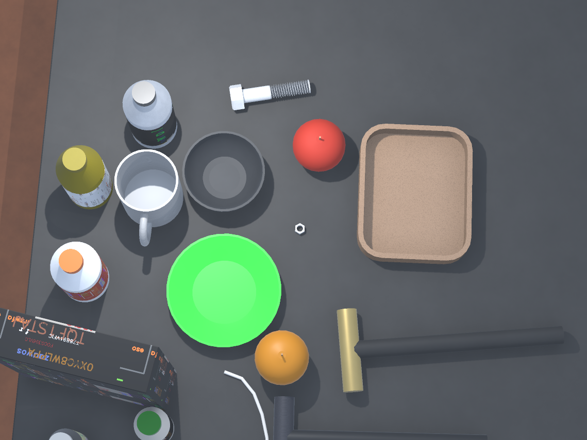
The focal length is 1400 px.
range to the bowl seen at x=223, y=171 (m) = 1.94
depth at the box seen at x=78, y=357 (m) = 1.59
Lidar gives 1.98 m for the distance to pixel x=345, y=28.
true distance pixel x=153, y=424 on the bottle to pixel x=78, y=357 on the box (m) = 0.2
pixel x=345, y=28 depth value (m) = 1.98
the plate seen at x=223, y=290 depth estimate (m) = 1.9
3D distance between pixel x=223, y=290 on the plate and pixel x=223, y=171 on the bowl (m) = 0.17
